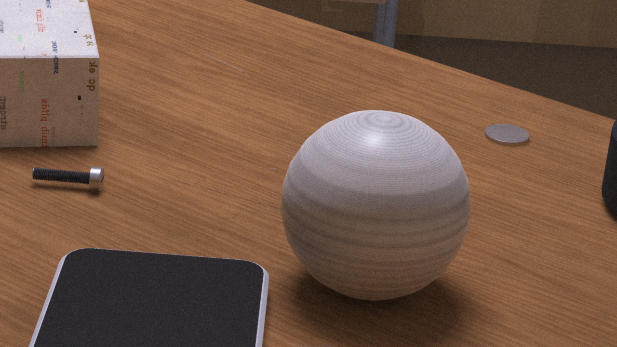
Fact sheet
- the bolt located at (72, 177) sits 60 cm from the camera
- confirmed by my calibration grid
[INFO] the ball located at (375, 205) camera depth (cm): 50.2
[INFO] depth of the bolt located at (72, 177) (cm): 60
